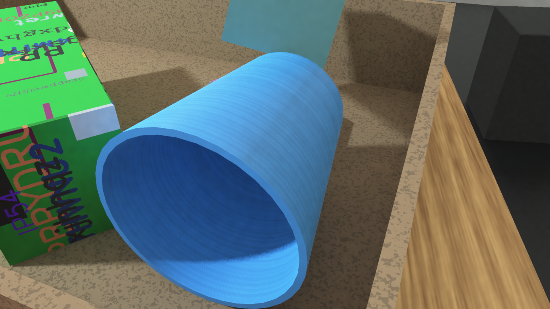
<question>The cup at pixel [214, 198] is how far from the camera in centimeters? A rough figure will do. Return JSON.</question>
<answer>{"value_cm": 22}</answer>
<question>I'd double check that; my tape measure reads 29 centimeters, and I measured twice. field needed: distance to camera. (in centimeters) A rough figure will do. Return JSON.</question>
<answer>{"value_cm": 29}</answer>
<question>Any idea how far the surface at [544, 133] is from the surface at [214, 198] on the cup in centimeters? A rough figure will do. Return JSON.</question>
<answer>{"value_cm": 243}</answer>
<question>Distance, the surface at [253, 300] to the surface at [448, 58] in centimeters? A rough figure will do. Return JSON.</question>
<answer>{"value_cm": 332}</answer>
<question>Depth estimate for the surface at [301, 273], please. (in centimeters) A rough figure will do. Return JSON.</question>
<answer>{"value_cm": 20}</answer>
